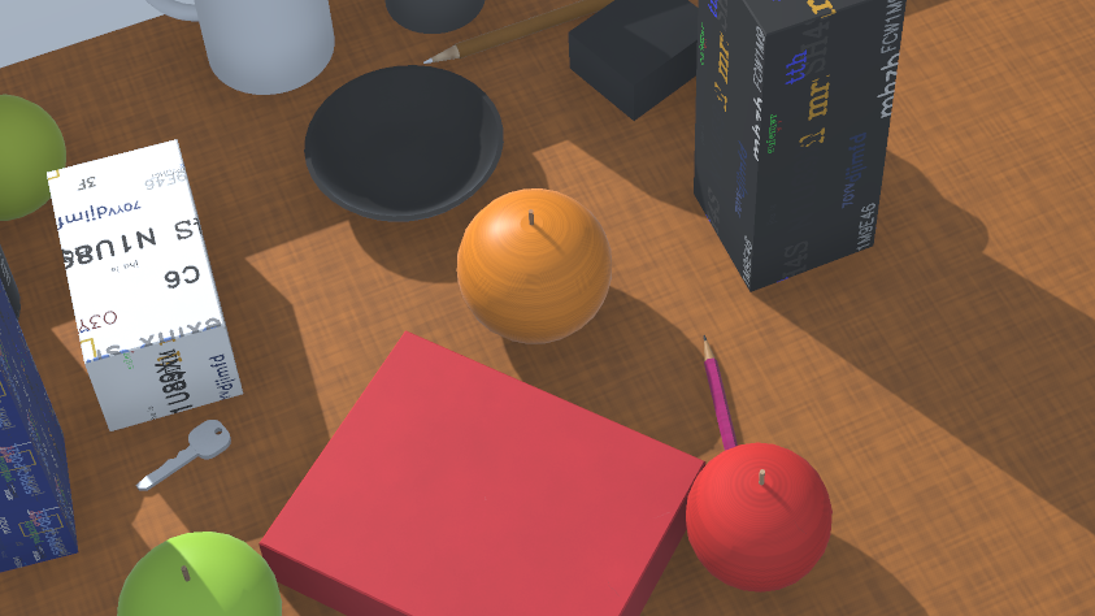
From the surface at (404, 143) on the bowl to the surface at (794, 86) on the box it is 0.28 m.
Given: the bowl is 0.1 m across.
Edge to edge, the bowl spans 0.1 m.
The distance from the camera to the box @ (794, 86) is 0.93 m.
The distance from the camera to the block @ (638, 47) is 1.11 m.
